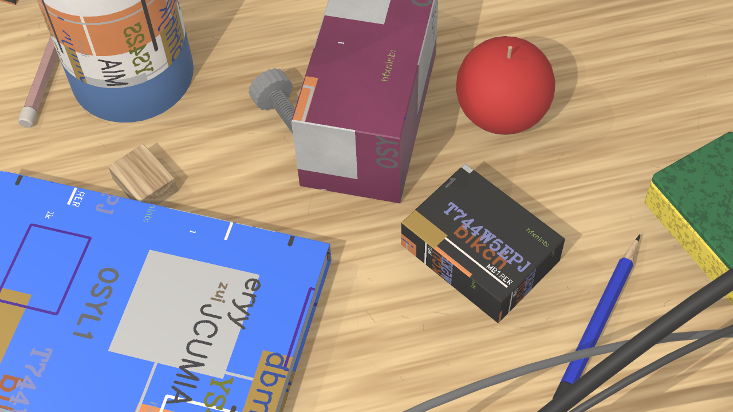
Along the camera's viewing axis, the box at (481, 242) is 74.1 centimeters out.
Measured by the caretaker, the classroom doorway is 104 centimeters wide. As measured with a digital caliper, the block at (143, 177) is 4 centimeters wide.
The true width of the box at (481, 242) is 8.7 centimeters.
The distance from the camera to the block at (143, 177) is 78.9 centimeters.
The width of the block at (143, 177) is 4 centimeters.
